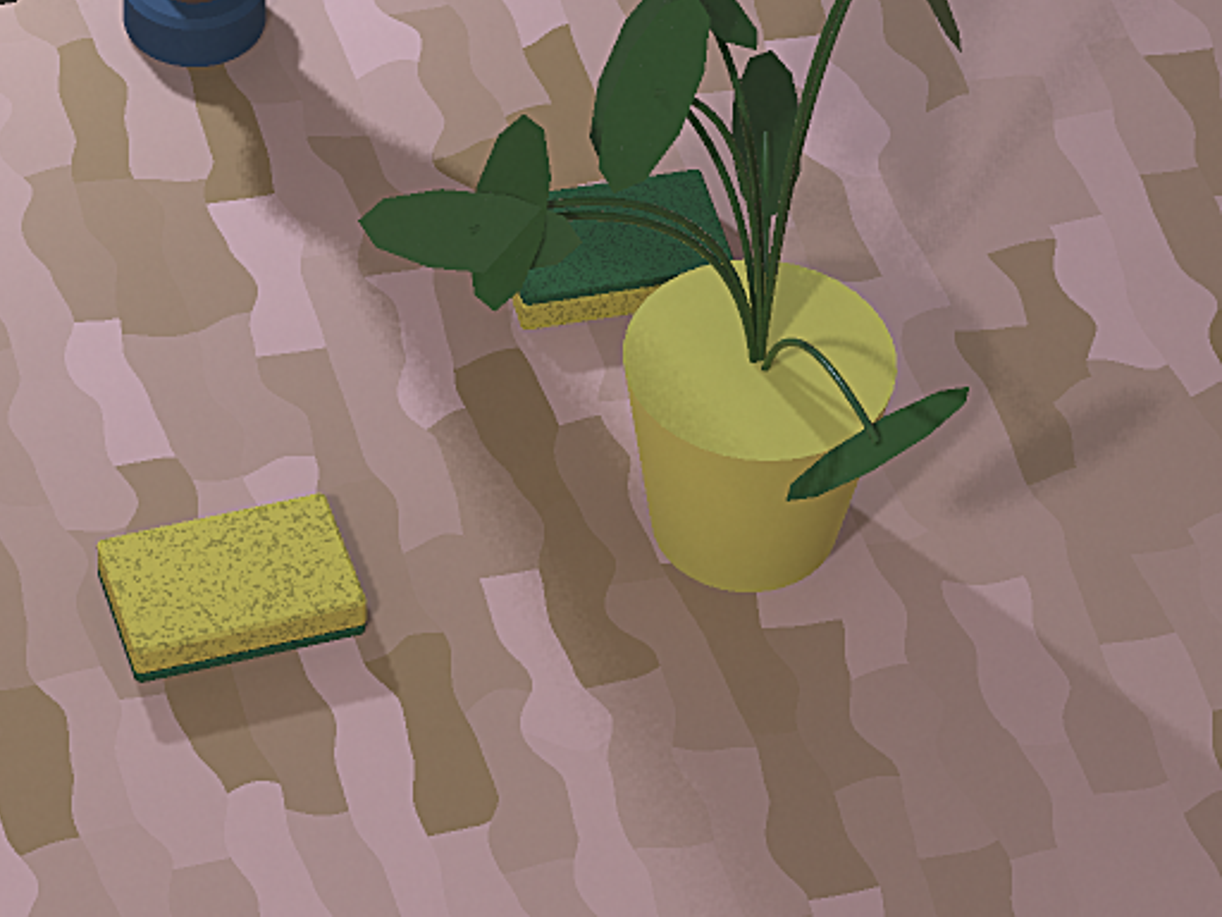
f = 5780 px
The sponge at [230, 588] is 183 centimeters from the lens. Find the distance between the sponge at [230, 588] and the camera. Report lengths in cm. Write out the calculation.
Depth = 183.0 cm (as stated)
There's nothing to calculate: the depth is 183.0 cm.
